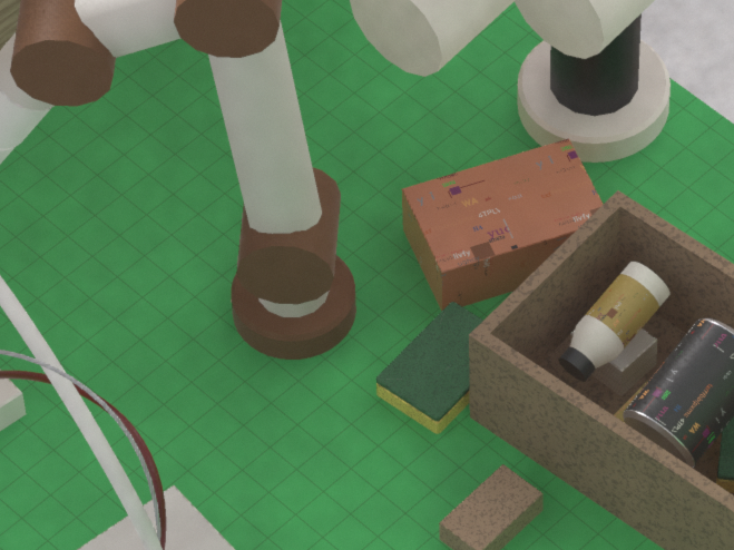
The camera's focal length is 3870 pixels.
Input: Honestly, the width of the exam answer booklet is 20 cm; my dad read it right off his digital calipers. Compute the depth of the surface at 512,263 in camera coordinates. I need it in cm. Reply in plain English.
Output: Roughly 338 cm.
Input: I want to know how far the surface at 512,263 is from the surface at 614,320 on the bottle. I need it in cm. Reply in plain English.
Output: Approximately 14 cm.
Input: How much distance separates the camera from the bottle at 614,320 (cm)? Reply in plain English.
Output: It's roughly 328 cm from the lens.
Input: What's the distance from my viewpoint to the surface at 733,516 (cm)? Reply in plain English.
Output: Roughly 313 cm from the viewpoint.
